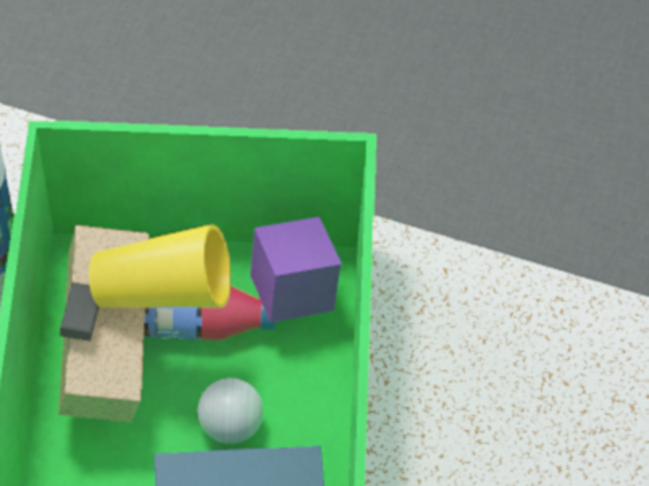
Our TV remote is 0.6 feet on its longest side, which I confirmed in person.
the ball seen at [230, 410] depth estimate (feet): 5.3
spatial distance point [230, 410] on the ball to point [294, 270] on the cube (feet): 0.4
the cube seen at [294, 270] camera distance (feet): 5.3
